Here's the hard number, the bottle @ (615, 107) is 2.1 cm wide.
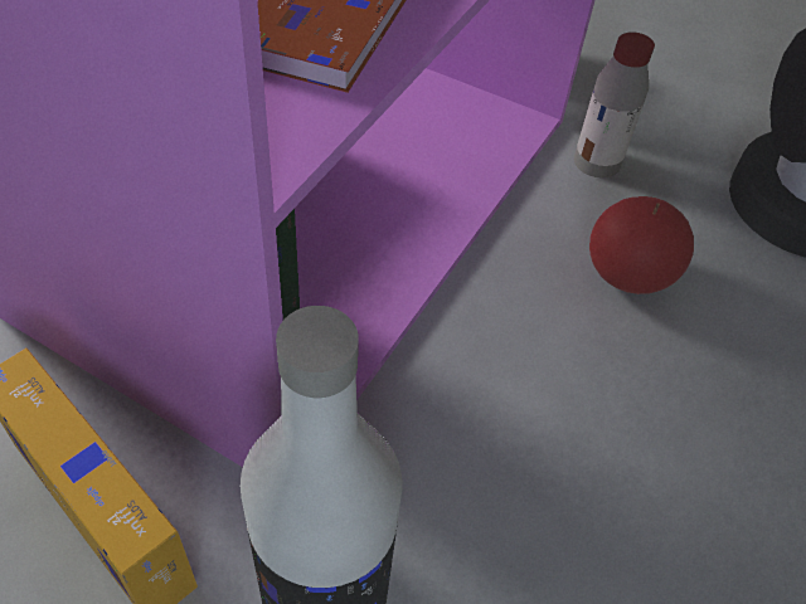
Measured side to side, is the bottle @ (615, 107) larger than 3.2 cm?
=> no
